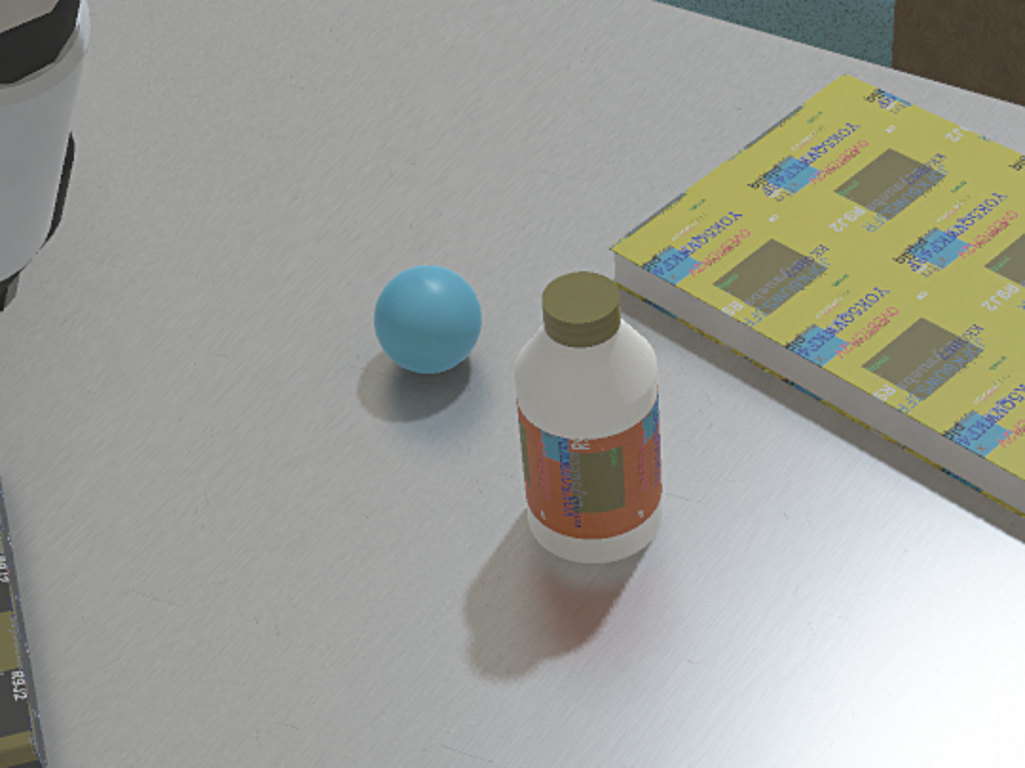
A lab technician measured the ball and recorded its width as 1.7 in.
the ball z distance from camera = 37.7 in
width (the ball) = 1.7 in
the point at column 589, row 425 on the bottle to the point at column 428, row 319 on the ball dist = 5 in
